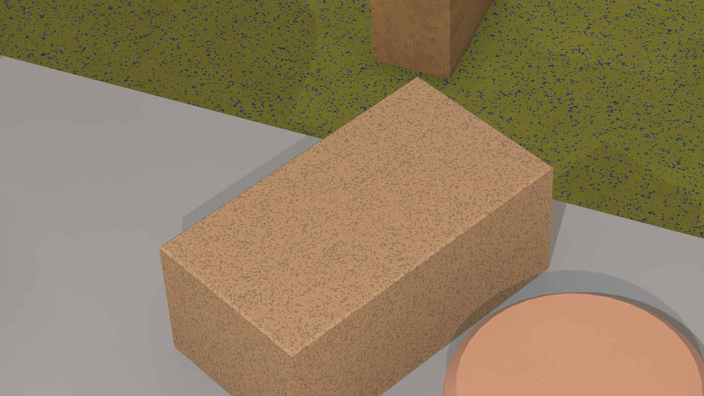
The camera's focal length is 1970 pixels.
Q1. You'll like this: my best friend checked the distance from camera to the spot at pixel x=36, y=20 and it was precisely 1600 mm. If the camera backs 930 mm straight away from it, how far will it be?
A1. 2530 mm

